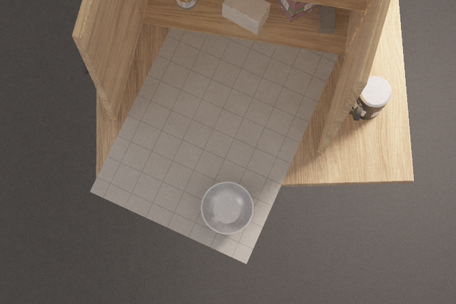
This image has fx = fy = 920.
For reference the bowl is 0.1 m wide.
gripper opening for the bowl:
0.1 m
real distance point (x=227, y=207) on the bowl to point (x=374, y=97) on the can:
0.4 m
